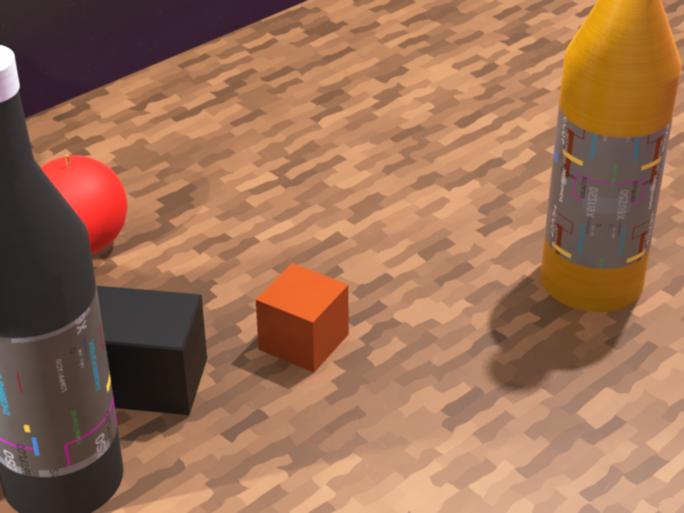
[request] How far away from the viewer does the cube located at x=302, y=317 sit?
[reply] 91.4 cm
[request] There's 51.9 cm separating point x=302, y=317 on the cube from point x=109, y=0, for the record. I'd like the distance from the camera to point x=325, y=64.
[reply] 126.3 cm
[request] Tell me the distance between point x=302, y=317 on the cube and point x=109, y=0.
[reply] 51.9 cm
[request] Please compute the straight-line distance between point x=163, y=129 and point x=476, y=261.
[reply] 31.4 cm
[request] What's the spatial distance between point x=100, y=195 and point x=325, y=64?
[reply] 33.4 cm
